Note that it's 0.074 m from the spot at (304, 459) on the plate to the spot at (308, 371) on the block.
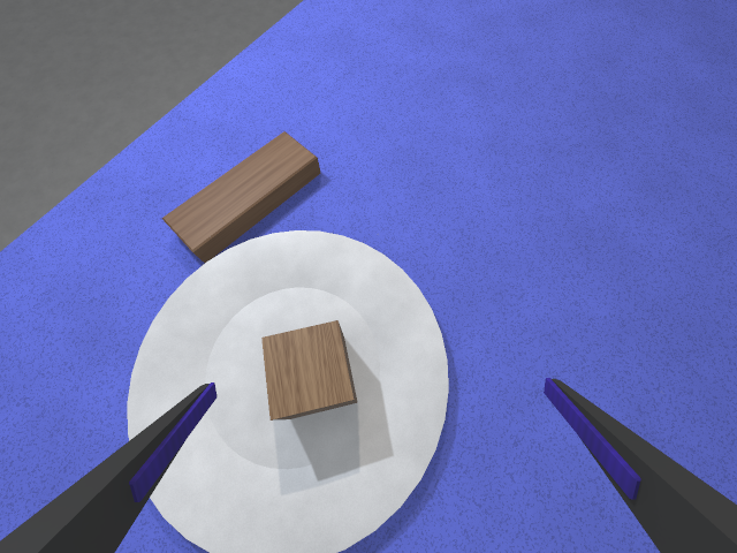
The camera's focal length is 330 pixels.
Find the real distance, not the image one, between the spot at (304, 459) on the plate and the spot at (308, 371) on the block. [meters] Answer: 0.074 metres
